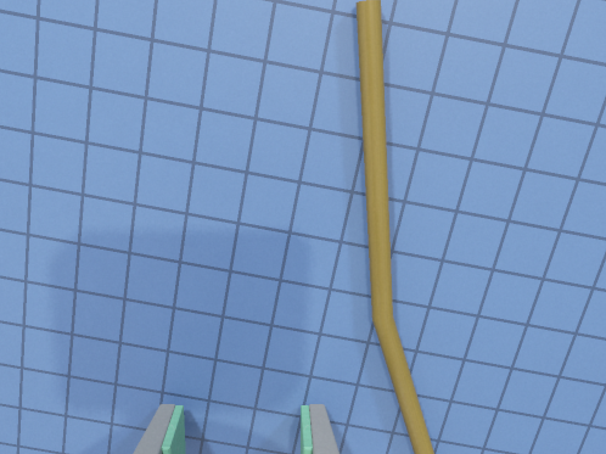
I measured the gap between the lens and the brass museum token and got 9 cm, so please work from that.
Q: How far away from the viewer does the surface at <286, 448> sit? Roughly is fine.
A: ~15 cm
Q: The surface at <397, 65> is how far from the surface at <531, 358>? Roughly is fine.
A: ~8 cm
